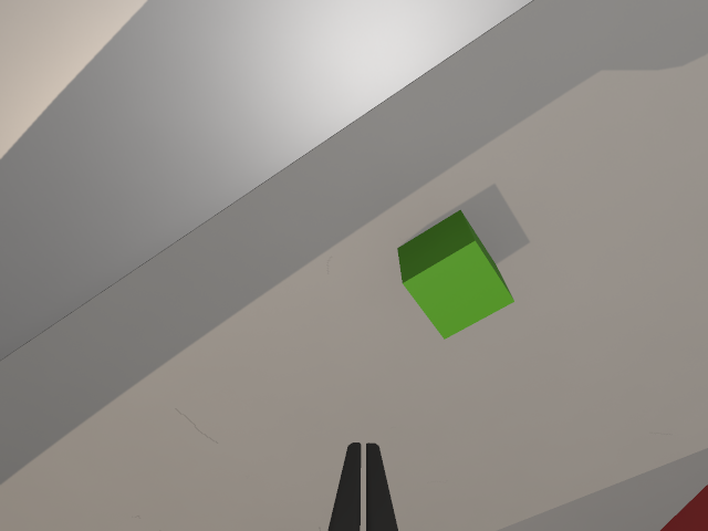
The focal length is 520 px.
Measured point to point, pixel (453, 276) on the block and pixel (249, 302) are 9.6 centimeters apart.
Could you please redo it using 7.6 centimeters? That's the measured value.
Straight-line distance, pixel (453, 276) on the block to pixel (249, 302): 7.6 centimeters.
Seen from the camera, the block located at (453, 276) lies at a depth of 15.3 centimeters.
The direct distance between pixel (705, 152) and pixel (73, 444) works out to 26.1 centimeters.
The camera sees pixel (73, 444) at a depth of 22.1 centimeters.
